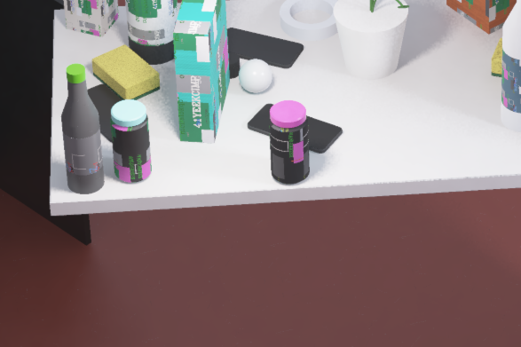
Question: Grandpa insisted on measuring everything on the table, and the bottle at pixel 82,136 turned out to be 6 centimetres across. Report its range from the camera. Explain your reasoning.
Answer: Physical size = 6.0 cm (given)
Edges: (62, 130), (98, 127)
Apparent size = √((98 - 62)² + (130 - 127)²) = 36 px
Focal length ≈ 2800 px
Distance from the camera = focal length × physical size / apparent size = 2800 × 6.0 / 36 = 466.7 cm
